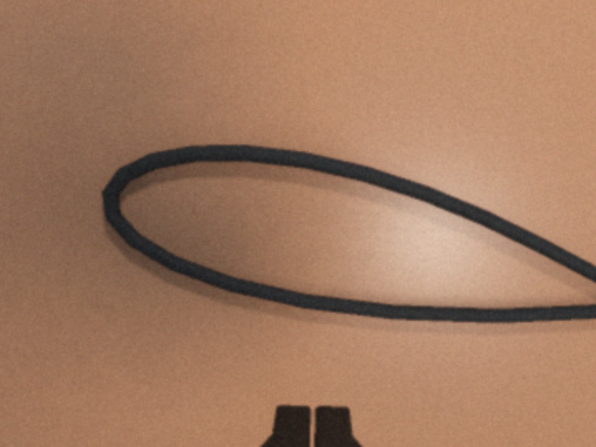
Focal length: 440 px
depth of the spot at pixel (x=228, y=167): 6.3 inches
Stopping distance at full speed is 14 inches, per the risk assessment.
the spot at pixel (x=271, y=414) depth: 7.1 inches
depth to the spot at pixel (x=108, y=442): 7.2 inches
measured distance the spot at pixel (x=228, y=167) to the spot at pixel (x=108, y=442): 5 inches
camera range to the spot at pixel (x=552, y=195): 6.3 inches
